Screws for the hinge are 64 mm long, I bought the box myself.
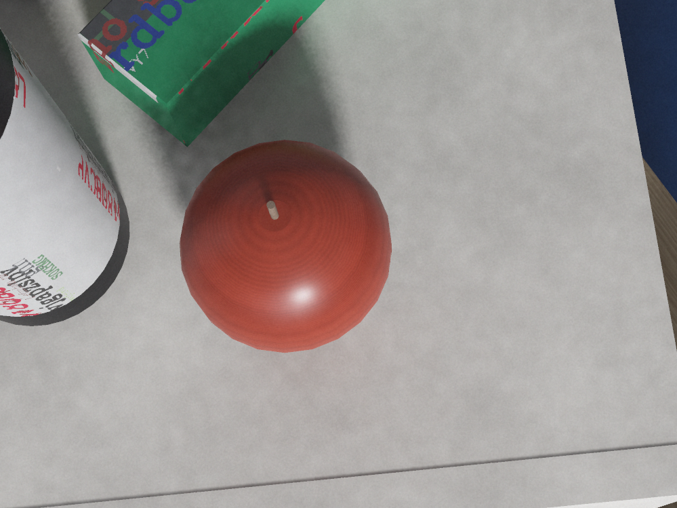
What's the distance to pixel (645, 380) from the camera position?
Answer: 385 mm.
